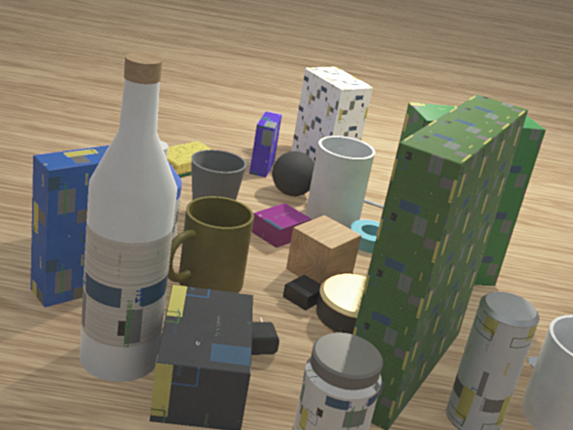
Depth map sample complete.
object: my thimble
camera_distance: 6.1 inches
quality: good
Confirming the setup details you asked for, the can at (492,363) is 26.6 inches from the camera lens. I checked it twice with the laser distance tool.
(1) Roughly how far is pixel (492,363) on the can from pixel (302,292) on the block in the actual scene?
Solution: Straight line: 9.6 inches.
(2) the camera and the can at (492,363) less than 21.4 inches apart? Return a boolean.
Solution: false
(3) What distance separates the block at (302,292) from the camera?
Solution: It's 33.5 inches away.
